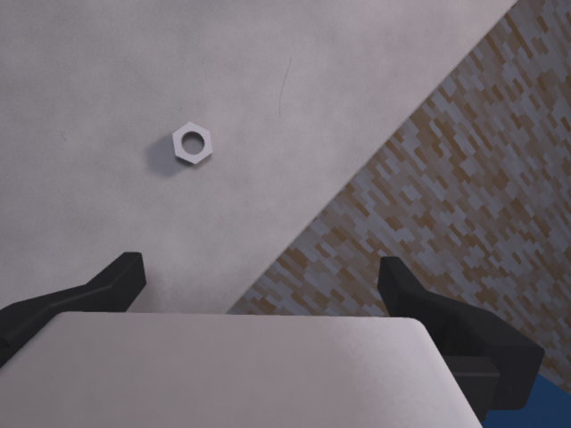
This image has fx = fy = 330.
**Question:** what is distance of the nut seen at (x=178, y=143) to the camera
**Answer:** 17.3 centimeters

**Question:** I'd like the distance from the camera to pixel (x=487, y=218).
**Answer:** 135.8 centimeters

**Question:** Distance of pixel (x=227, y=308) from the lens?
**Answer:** 20.7 centimeters

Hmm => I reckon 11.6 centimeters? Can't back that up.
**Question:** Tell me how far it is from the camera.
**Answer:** 20.7 centimeters

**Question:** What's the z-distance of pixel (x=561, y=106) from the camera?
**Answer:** 133.8 centimeters

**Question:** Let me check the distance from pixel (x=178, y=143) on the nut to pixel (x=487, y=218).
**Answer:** 148.7 centimeters

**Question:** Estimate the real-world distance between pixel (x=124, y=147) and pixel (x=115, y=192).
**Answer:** 2.5 centimeters

